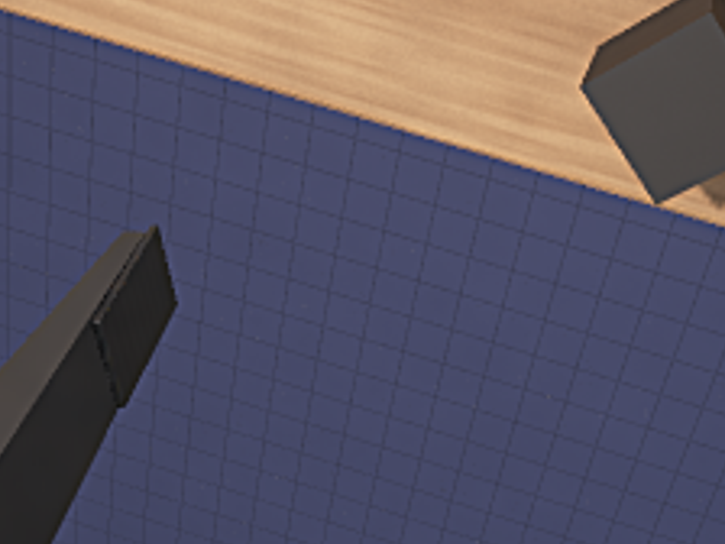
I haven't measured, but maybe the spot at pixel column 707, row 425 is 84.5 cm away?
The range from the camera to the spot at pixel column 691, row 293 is 106.6 cm.
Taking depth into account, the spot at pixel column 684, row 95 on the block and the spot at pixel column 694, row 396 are 101.9 cm apart.
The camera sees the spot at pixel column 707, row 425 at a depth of 114.4 cm.
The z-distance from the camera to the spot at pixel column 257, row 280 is 125.8 cm.
